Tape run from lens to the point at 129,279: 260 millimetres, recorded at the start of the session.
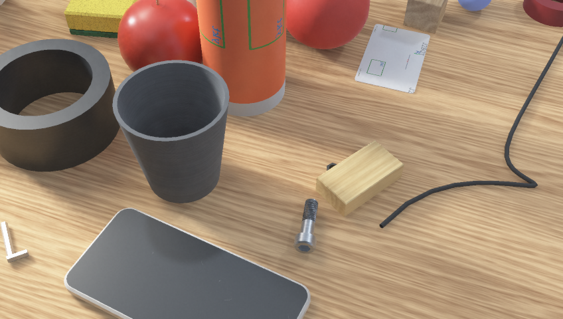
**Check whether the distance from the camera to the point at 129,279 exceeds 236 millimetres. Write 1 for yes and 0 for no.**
1

